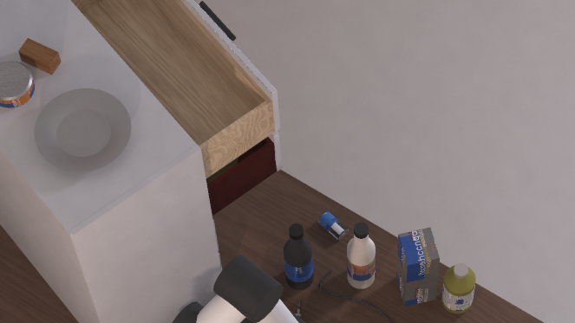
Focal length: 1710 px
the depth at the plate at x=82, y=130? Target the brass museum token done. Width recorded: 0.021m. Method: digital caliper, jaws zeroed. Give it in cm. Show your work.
Physical size ≈ 17.4 cm
Edges: (35, 130), (130, 130)
Apparent size = 130 - 35 = 95 px
Depth = focal length · physical size / apparent size = 1710 · 17.4 / 95 = 313.2 cm
